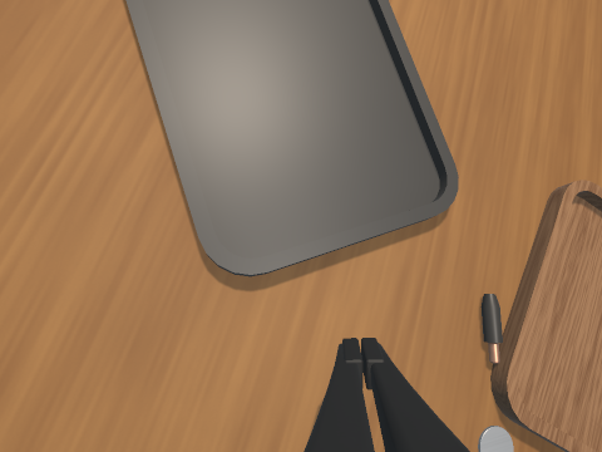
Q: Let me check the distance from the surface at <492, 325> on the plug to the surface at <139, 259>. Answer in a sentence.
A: Measured in 3D, the distance from the surface at <492, 325> on the plug to the surface at <139, 259> is 185 mm.
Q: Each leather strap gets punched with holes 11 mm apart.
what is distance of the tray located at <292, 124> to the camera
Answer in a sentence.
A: The tray located at <292, 124> sits 195 mm from the camera.
